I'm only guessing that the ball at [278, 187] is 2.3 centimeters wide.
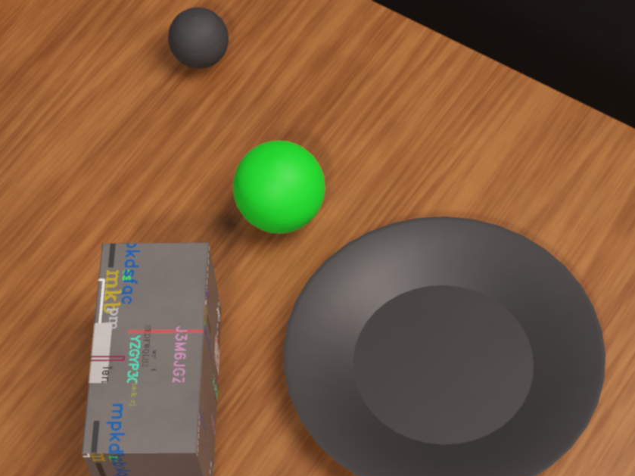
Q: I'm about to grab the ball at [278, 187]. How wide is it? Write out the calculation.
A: Depth: about 90.7 cm
Opposite edges: (246, 154), (311, 219)
Size in pixels = sqrt((311 - 246)^2 + (219 - 154)^2) = 92 px
Focal length: about 1490 px
Actual size = depth * size in pixels / focal length = 90.7 * 92 / 1490 = 5.6 cm
